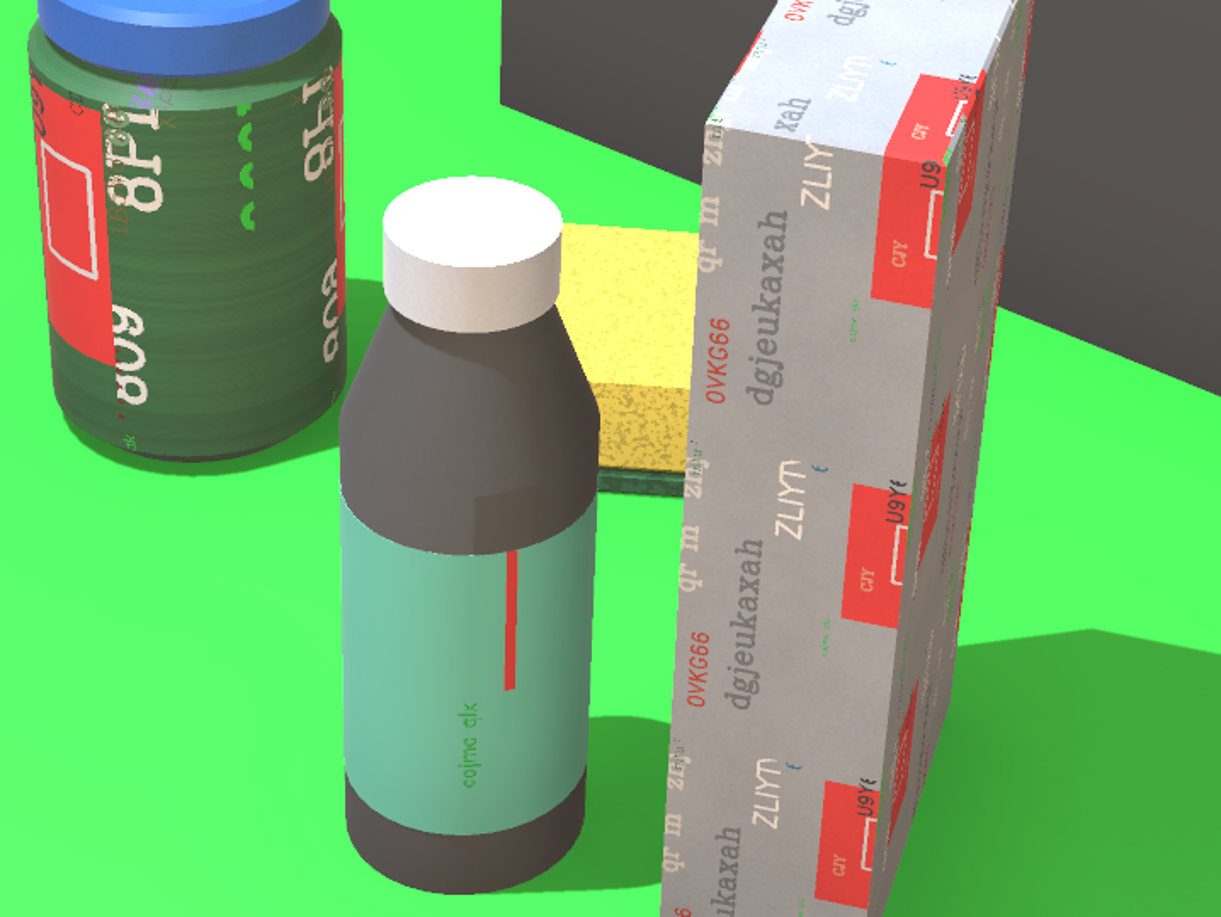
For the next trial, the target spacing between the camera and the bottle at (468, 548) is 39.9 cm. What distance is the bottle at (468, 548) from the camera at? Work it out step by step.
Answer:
Physical span: about 4.4 cm
Edge pixels: (340, 535), (596, 535)
Apparent span = 596 - 340 = 256 px
Focal length: about 2880 px
Distance = focal length * physical span / apparent span = 2880 * 4.4 / 256 = 49.5 cm
